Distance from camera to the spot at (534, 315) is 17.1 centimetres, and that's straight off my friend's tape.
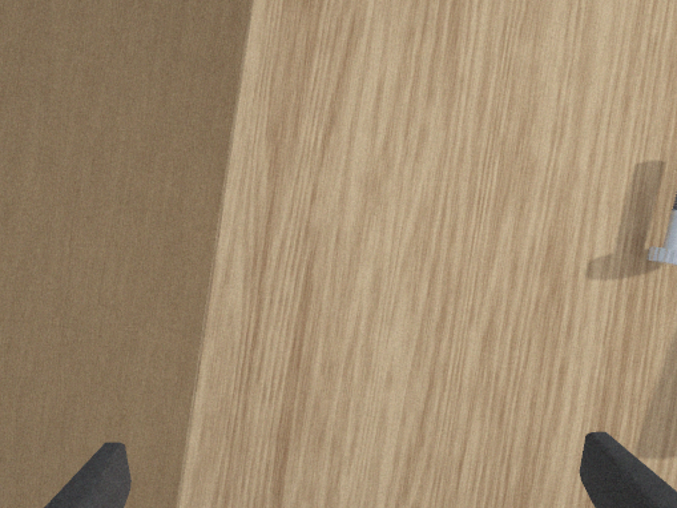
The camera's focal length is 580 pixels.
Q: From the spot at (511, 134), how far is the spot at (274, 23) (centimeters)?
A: 7.7 centimetres
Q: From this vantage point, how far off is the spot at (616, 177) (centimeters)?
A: 16.8 centimetres
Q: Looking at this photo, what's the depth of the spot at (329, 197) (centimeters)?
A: 17.2 centimetres
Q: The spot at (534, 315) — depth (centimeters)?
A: 17.1 centimetres
